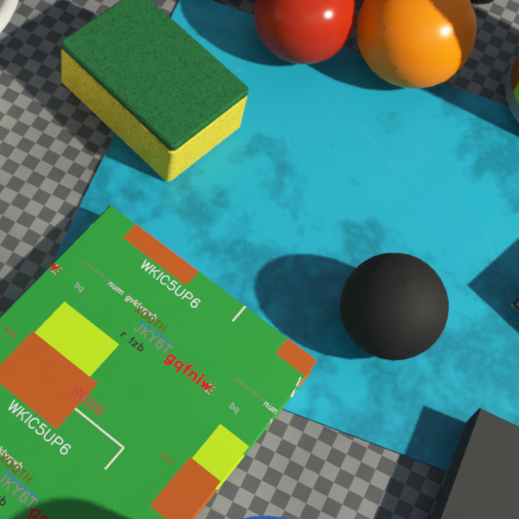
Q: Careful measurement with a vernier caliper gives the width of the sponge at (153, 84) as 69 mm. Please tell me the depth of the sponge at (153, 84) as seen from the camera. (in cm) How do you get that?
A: Real span = 6.9 cm, as given
Endpoints: (109, 126), (193, 38)
Span in pixels = sqrt((193 - 109)^2 + (126 - 38)^2) = 122 px
Focal length: about 1170 px
Depth = focal length * real span / span in pixels = 1170 * 6.9 / 122 = 66.2 cm
